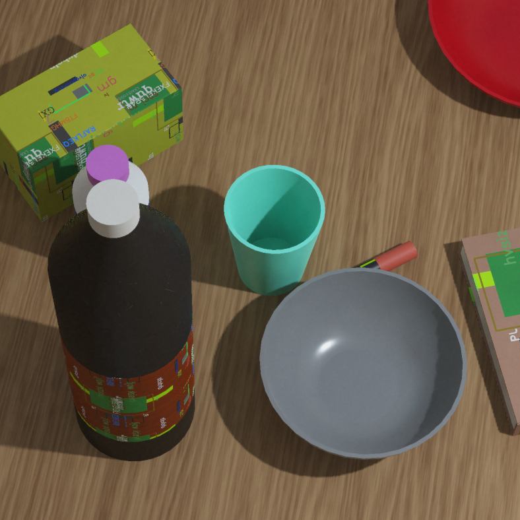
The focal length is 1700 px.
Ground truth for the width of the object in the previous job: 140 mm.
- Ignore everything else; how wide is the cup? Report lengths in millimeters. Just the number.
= 72
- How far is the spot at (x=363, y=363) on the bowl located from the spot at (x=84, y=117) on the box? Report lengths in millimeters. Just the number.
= 278
